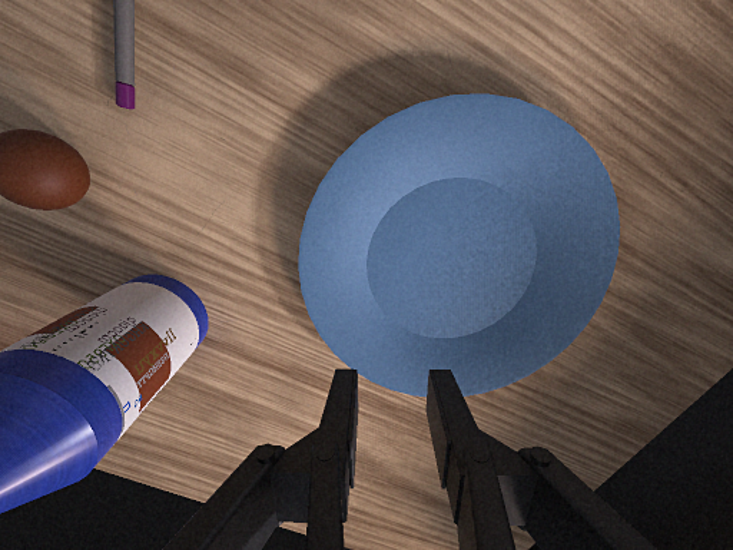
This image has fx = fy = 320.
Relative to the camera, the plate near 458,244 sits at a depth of 0.214 m.
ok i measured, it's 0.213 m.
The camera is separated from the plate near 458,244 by 0.213 m.
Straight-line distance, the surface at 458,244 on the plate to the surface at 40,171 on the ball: 0.237 m.
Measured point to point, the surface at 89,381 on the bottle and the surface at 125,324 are 0.038 m apart.
